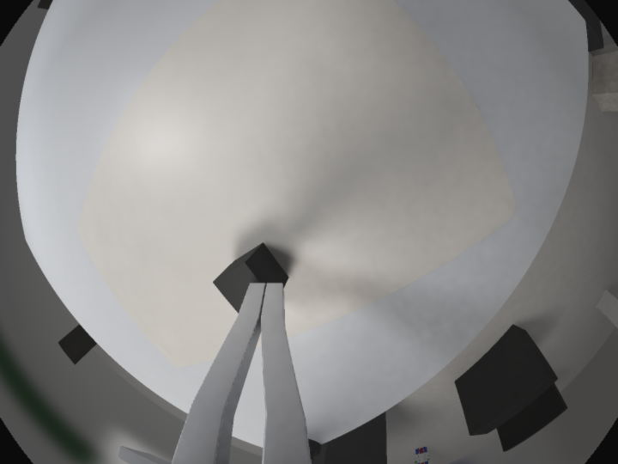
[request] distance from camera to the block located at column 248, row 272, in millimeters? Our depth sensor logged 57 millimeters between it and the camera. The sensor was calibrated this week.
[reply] 57 millimeters
